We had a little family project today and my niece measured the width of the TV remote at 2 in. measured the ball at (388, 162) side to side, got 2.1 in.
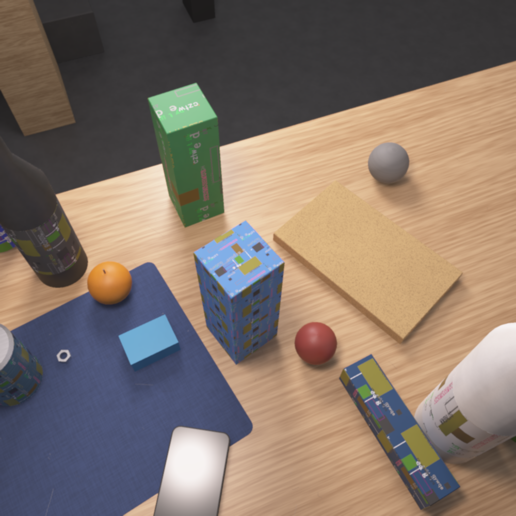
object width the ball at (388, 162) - 2.1 in
